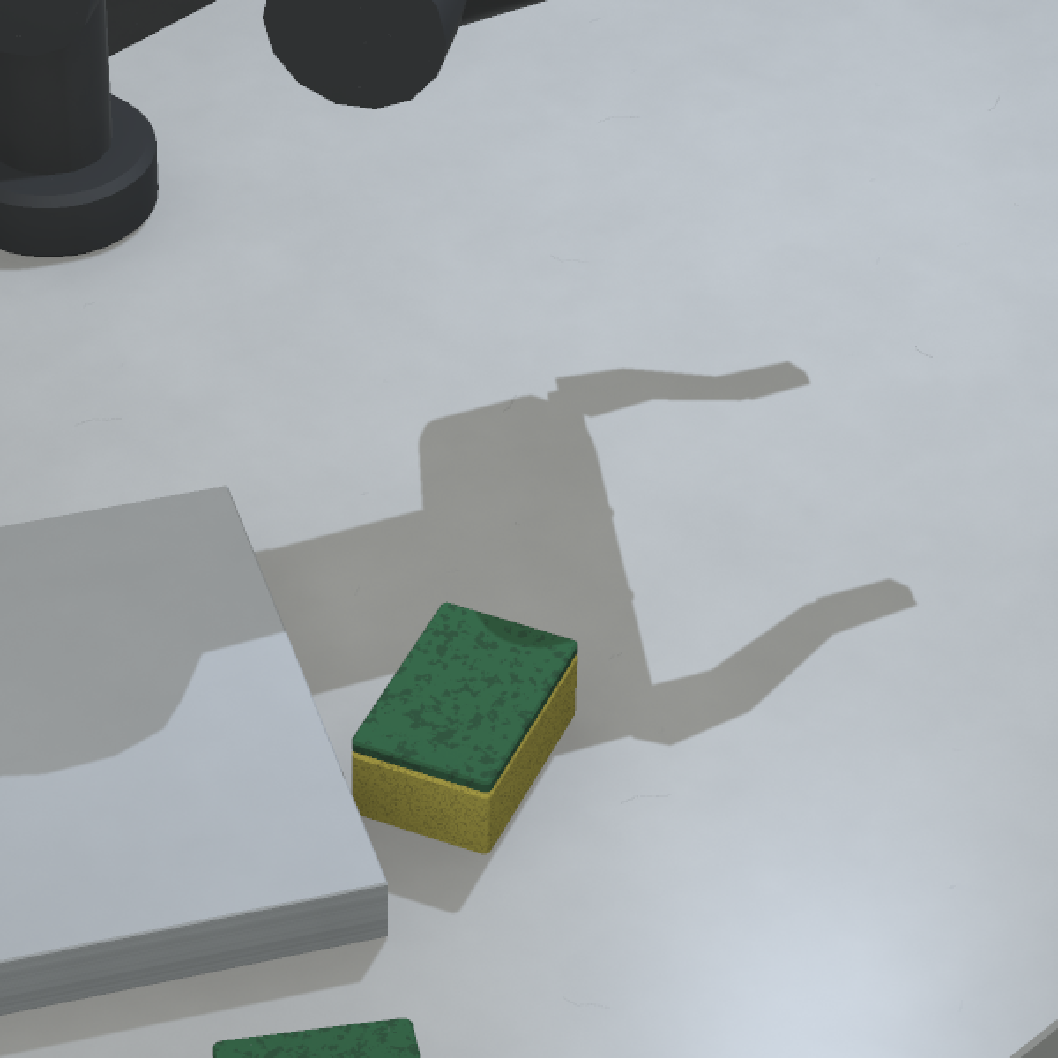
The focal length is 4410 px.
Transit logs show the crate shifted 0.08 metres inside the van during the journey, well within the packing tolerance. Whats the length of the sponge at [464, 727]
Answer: 0.1 metres.
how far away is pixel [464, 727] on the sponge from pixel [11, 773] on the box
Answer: 0.18 metres.
